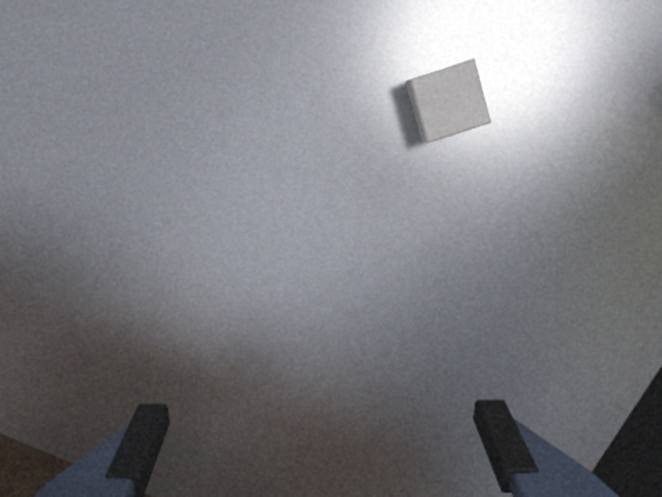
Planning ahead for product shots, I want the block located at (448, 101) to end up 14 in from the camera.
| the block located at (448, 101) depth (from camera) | 15.6 in. |
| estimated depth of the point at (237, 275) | 19.3 in. |
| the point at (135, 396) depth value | 20.8 in. |
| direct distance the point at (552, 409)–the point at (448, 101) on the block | 11.5 in. |
